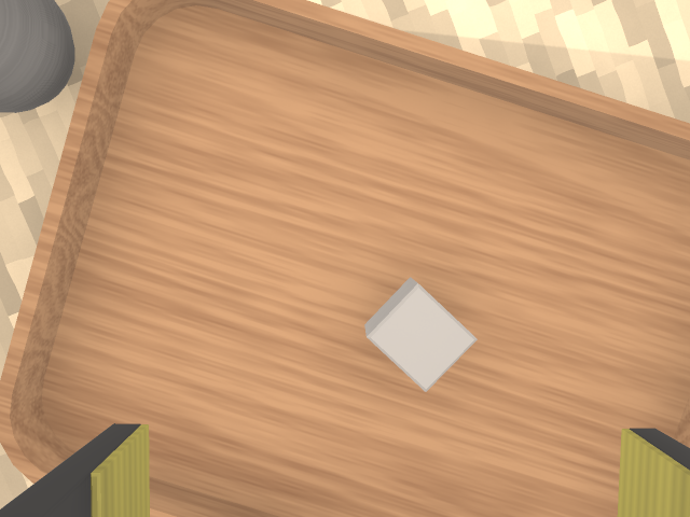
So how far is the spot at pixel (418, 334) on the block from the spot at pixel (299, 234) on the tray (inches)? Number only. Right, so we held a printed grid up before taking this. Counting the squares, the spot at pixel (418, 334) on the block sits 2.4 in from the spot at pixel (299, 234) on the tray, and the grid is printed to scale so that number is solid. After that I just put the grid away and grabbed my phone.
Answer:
2.4
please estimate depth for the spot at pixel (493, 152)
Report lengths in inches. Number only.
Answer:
7.1
